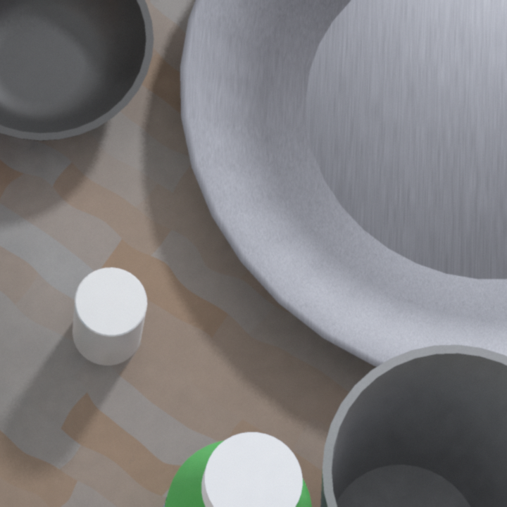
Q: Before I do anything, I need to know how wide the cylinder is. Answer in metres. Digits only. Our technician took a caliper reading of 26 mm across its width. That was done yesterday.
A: 0.026
